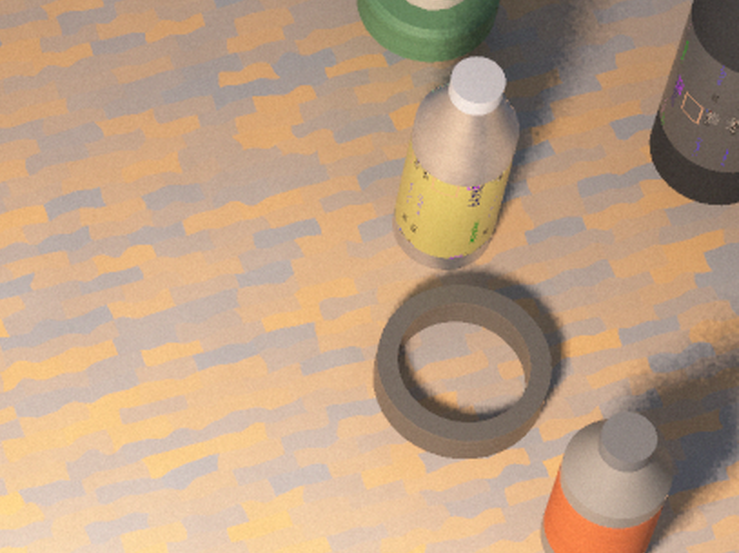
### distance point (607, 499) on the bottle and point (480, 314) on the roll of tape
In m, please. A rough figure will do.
0.2 m.

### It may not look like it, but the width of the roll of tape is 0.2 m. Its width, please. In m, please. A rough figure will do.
0.2 m.

